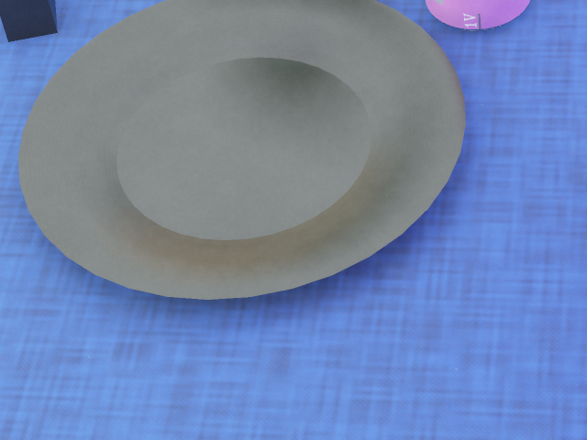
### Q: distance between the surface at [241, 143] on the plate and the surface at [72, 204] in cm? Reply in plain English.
I get 10.7 centimetres.

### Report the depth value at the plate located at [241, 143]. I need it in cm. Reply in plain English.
Somewhere near 107.1 centimetres.

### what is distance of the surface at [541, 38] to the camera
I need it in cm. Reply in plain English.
Roughly 110.7 centimetres.

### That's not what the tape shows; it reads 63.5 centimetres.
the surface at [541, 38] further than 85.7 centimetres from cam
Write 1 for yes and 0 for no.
0

